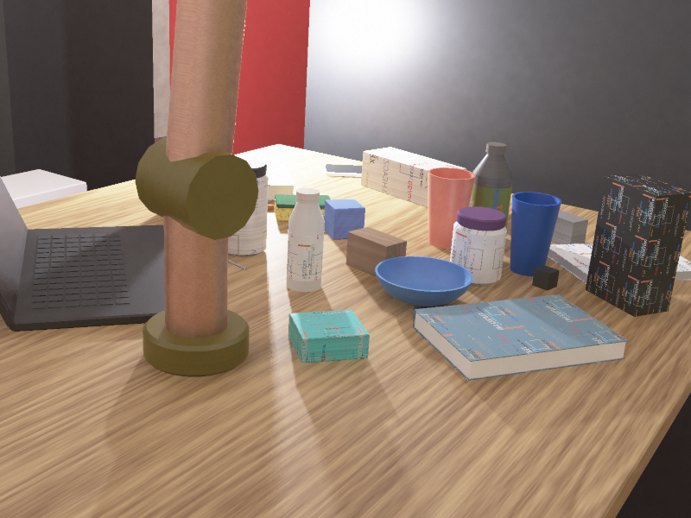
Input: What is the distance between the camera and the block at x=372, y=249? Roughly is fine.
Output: Somewhere near 118 cm.
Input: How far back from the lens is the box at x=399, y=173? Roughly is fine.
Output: Close to 156 cm.
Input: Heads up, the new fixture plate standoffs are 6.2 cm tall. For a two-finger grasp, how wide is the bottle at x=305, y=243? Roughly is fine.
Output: I'd estimate 5 cm.
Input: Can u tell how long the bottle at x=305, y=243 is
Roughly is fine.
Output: Around 13 cm long.
